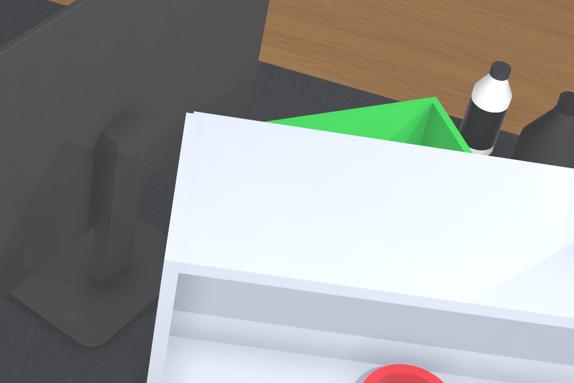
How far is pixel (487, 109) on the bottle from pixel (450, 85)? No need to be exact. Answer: 5 feet.
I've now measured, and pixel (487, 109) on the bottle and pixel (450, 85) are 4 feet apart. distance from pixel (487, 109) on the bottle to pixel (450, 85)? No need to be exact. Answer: 4 feet.
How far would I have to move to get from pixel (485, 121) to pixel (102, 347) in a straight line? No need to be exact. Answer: 2 feet.
